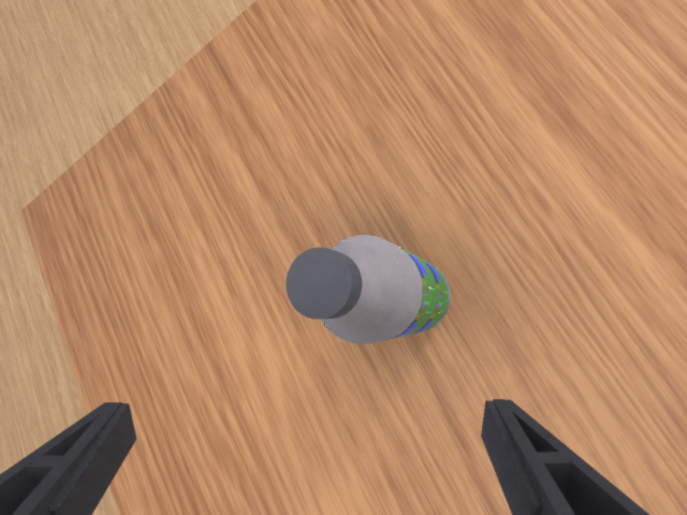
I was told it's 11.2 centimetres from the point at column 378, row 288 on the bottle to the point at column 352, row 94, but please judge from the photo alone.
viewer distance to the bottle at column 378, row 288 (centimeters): 20.6
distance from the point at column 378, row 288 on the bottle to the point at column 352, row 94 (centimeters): 24.6
